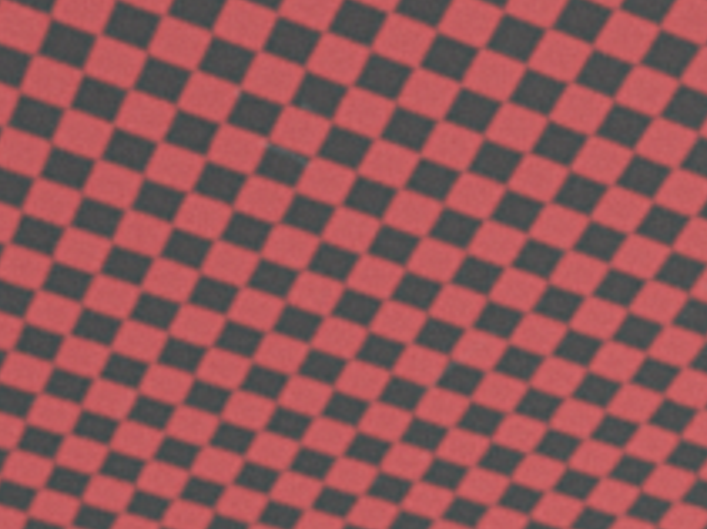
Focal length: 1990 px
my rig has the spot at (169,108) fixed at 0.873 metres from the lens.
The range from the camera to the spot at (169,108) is 0.873 metres.
